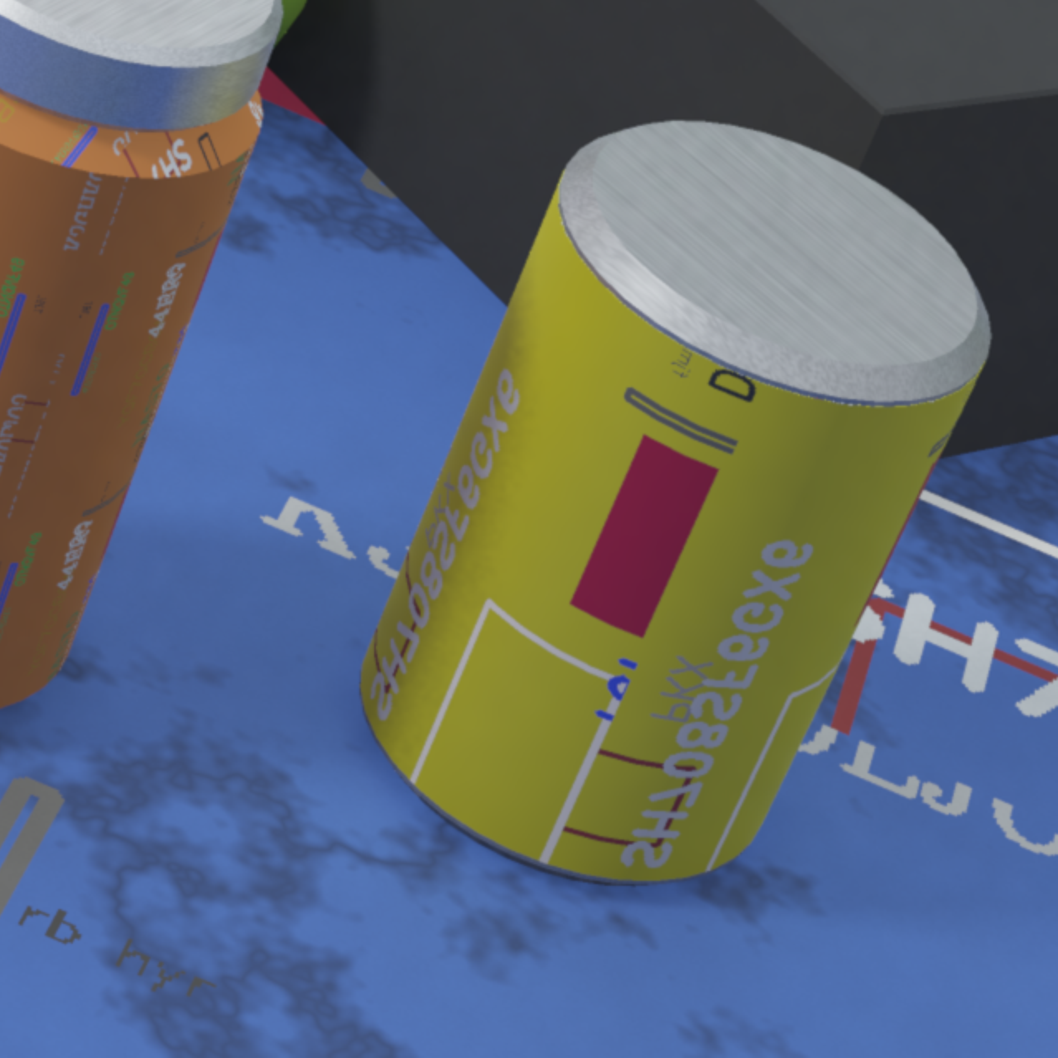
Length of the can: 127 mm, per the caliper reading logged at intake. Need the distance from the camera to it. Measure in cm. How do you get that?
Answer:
Real size = 12.7 cm (as stated)
Edge pixels: (527, 865), (820, 154)
Size in pixels = √((820 − 527)² + (865 − 154)²) = 769 px
Focal length ≈ 4540 px
Distance from the camera = focal length × real size ÷ size in pixels = 4540 × 12.7 ÷ 769 = 75.0 cm
